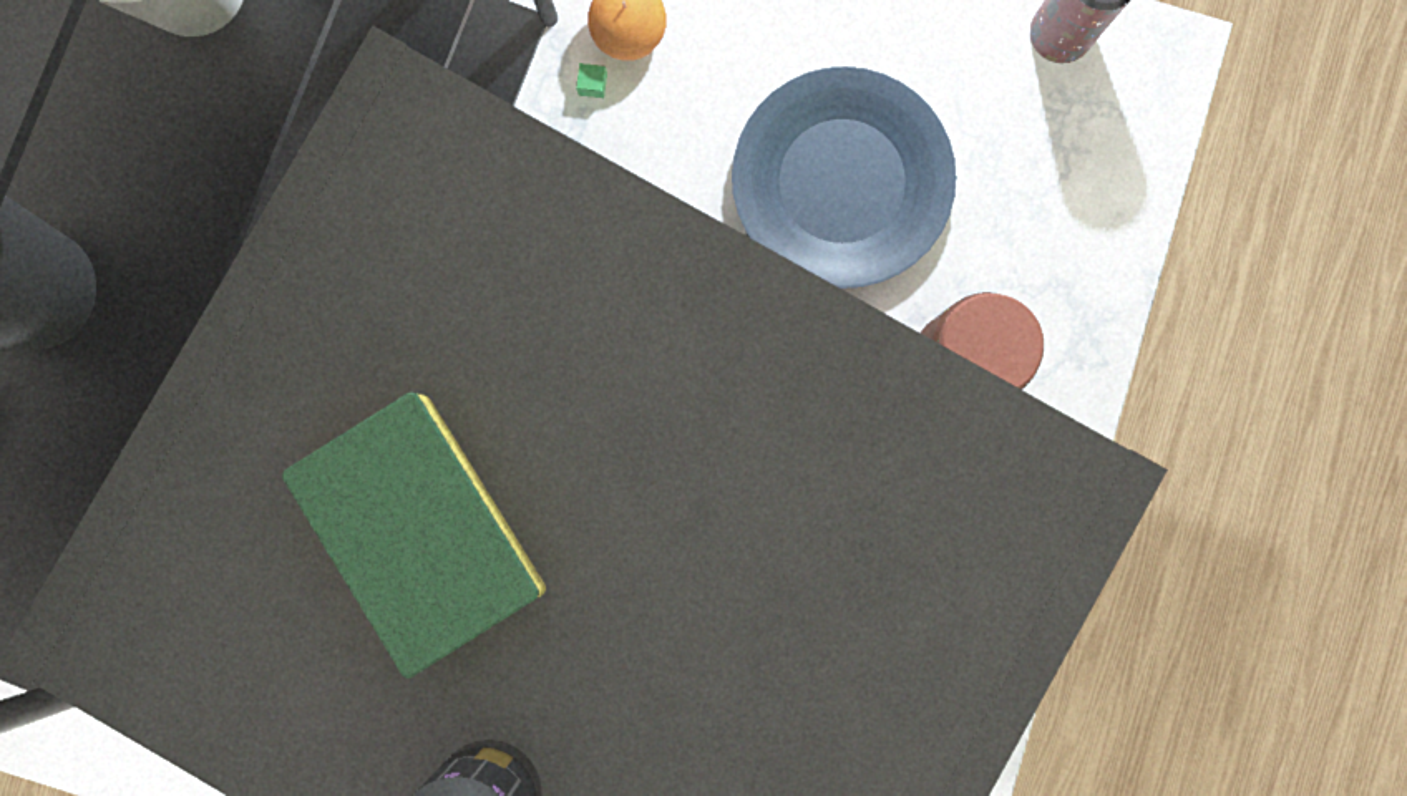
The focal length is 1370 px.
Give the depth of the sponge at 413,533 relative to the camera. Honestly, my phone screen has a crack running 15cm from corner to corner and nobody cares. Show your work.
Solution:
Physical span ≈ 6.6 cm
Edges: (343, 576), (484, 489)
Apparent span = √((484 − 343)² + (576 − 489)²) = 166 px
Depth = focal length × physical span / apparent span = 1370 × 6.6 / 166 = 54.5 cm
